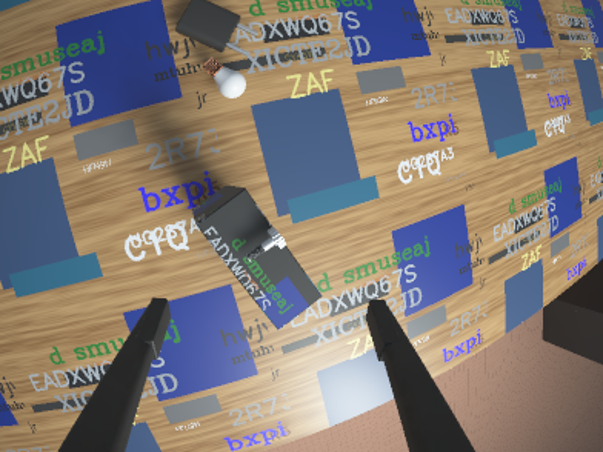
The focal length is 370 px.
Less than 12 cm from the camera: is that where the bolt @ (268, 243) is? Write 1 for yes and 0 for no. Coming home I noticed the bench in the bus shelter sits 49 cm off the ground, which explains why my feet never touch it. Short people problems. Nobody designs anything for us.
0.
